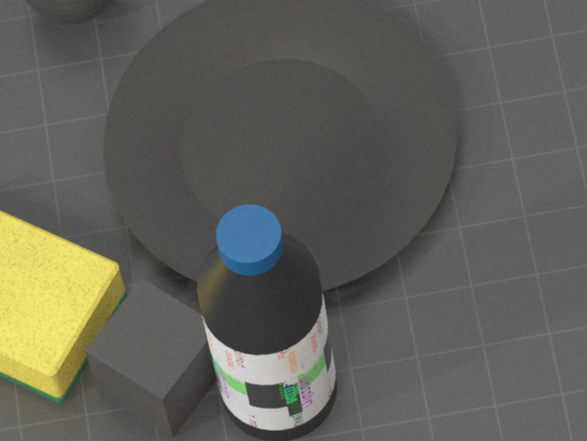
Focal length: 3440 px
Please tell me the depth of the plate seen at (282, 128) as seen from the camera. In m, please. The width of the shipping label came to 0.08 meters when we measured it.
1.8
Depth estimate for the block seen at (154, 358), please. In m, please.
1.69
